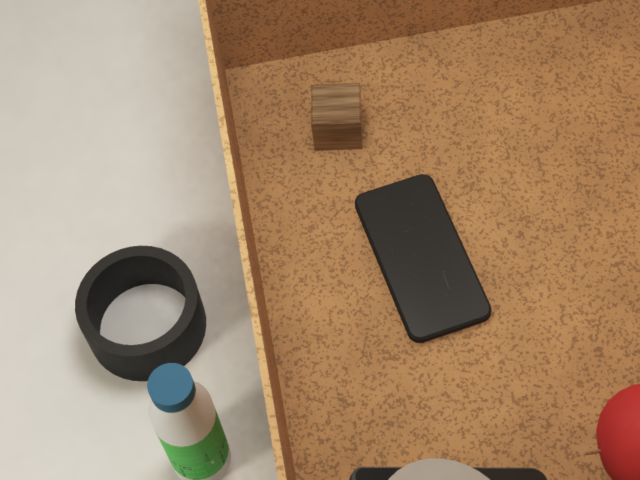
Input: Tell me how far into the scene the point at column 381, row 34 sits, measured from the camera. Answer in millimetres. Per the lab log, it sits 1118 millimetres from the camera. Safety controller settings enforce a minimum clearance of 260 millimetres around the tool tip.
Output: 1118 millimetres
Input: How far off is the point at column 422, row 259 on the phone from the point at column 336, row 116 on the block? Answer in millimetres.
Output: 139 millimetres
